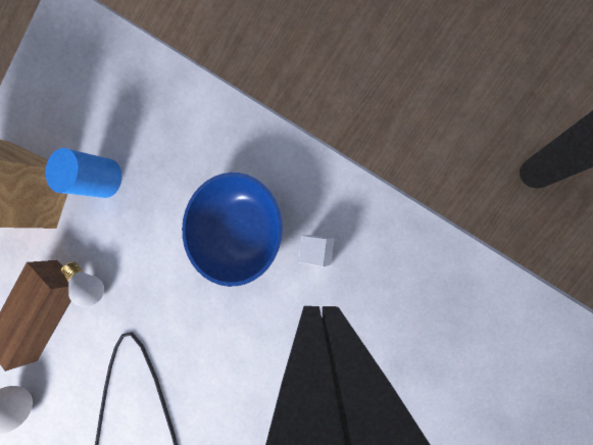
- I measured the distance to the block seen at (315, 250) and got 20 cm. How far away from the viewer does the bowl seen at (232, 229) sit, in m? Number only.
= 0.233
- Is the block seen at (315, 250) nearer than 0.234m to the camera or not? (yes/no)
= yes
